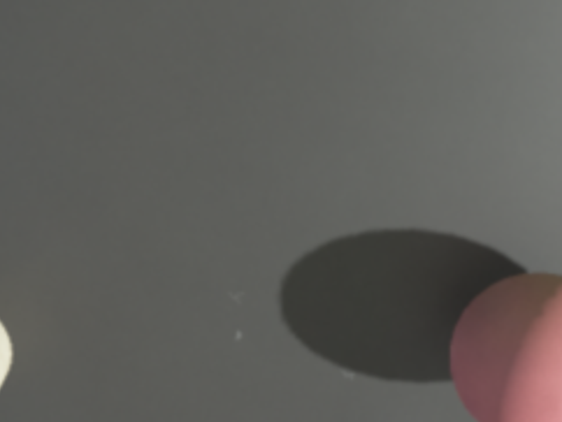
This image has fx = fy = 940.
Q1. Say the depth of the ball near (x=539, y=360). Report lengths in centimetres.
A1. 20.7 cm

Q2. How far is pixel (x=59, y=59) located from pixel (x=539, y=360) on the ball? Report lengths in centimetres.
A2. 13 cm

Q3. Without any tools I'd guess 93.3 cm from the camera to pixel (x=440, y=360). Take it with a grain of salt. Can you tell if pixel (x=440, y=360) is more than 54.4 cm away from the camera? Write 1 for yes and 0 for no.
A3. 0

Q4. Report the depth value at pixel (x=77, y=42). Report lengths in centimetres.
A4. 22.3 cm

